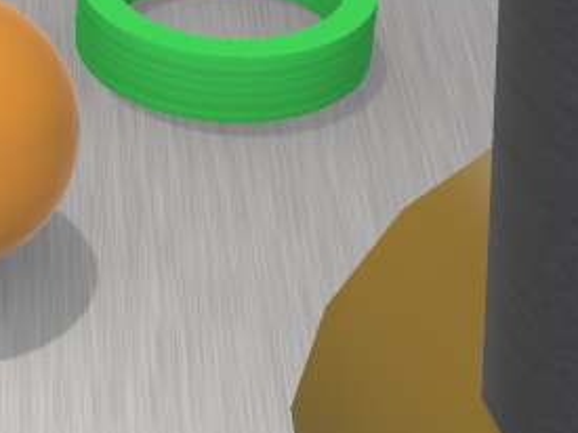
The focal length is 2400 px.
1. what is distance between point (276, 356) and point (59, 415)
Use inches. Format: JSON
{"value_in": 2.5}
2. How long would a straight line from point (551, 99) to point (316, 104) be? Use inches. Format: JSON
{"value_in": 16.9}
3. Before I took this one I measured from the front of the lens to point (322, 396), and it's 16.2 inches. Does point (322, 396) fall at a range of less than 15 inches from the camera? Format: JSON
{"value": false}
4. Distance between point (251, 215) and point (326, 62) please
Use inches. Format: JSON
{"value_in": 2.6}
